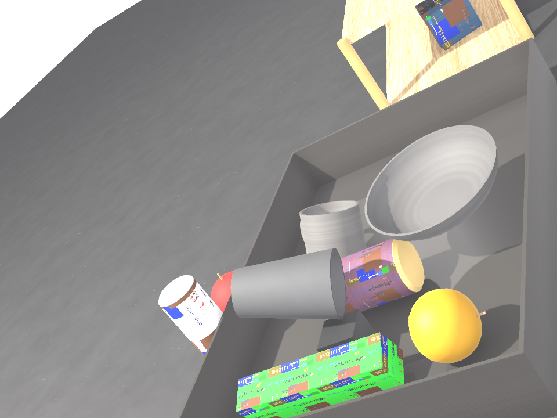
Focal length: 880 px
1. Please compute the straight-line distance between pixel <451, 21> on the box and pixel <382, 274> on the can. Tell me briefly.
approx 26.4 inches
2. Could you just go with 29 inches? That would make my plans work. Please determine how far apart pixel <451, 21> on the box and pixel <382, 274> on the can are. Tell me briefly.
26.4 inches
